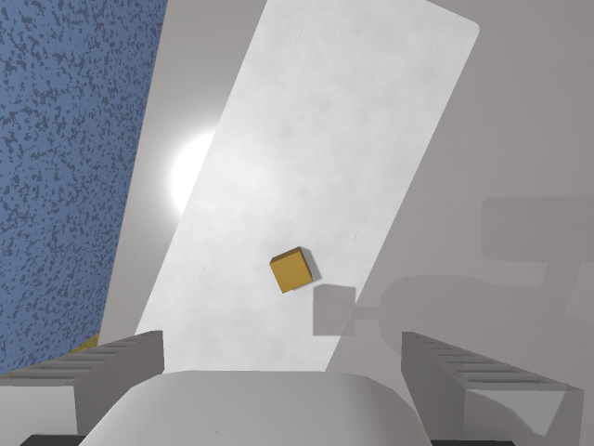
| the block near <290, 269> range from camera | 35.2 cm |
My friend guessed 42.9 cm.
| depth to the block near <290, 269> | 35.2 cm |
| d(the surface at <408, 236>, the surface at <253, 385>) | 34.5 cm |
